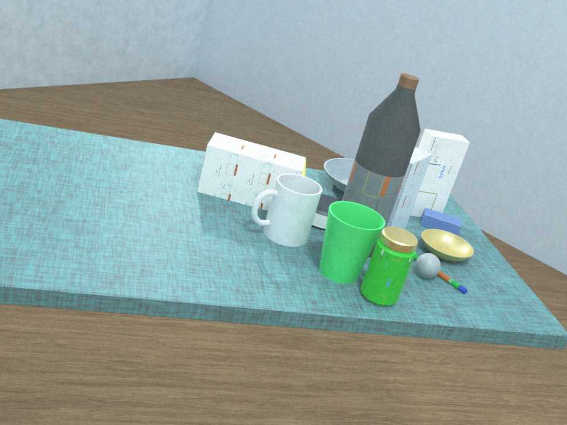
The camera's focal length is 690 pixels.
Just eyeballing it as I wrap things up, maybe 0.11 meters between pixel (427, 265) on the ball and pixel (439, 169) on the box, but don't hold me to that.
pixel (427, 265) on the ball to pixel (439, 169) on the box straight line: 0.28 meters.
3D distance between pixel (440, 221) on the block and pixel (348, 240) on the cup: 0.37 meters.
